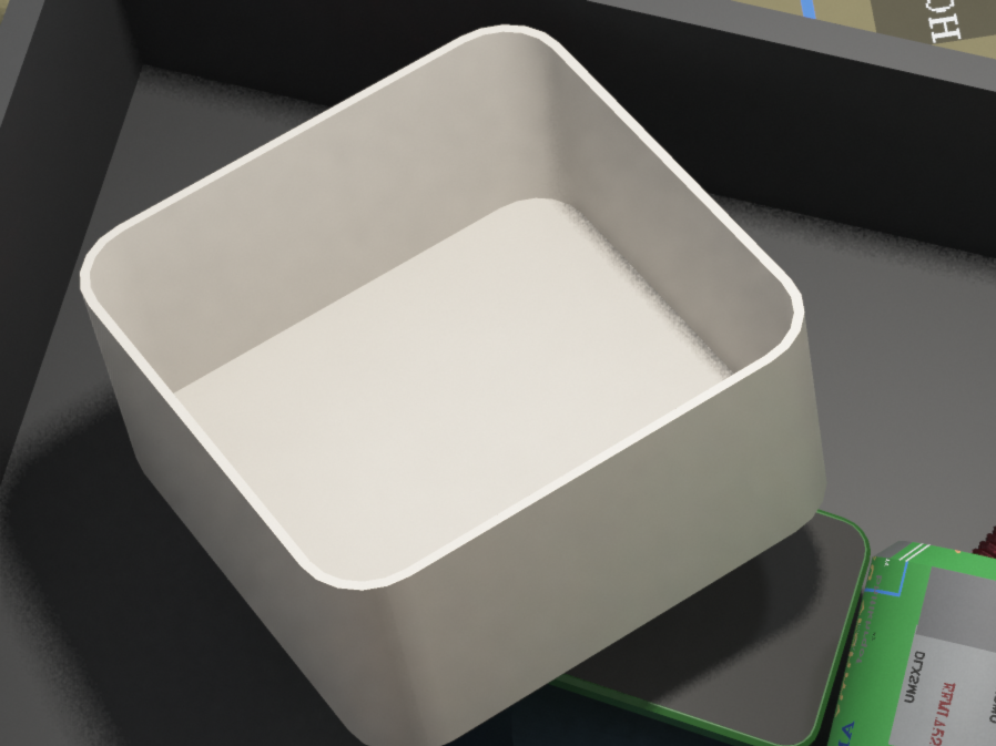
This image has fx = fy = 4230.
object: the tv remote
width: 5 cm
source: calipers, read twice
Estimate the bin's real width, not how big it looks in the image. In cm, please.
18 cm.
